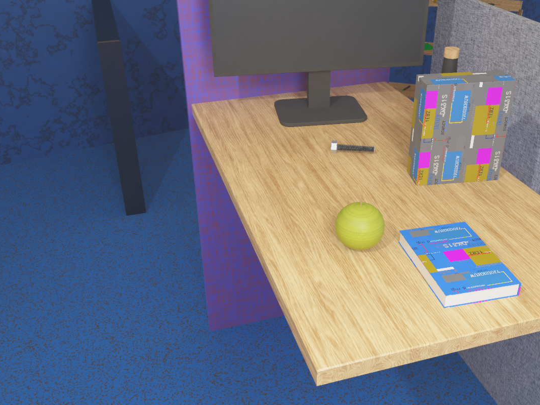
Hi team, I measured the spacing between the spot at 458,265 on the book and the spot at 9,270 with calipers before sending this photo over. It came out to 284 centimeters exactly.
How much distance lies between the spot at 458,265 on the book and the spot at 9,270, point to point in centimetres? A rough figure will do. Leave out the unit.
284

